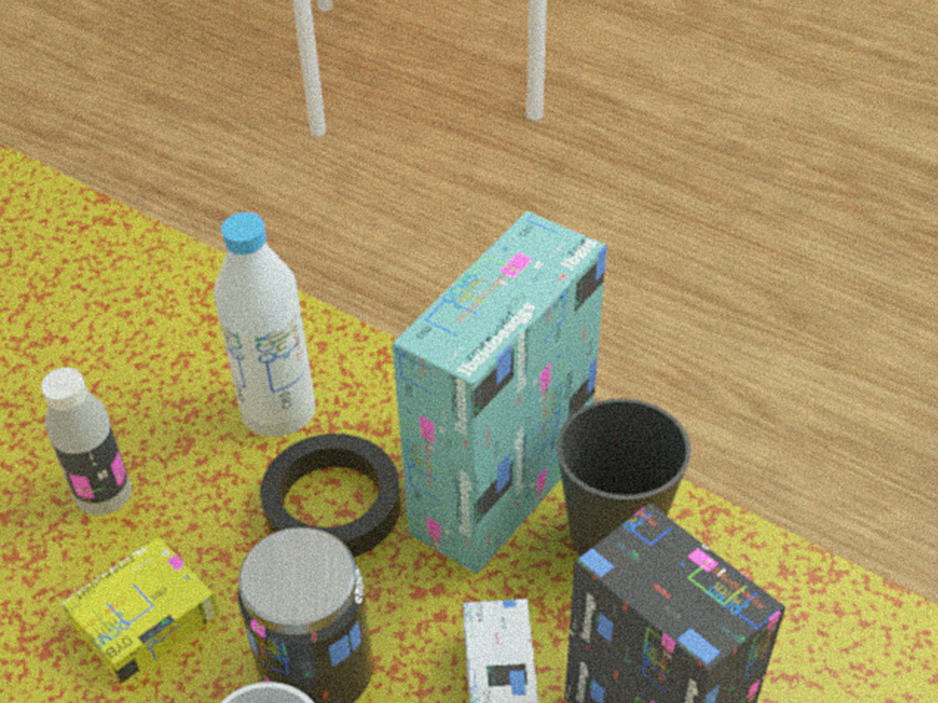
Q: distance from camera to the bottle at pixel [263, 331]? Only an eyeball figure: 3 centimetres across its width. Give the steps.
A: Real span ≈ 6.0 cm
Opposite edges: (221, 332), (301, 316)
Apparent span = √((301 - 221)² + (332 - 316)²) = 82 px
Focal length ≈ 1380 px
Distance = focal length × real span / apparent span = 1380 × 6.0 / 82 = 101.0 cm
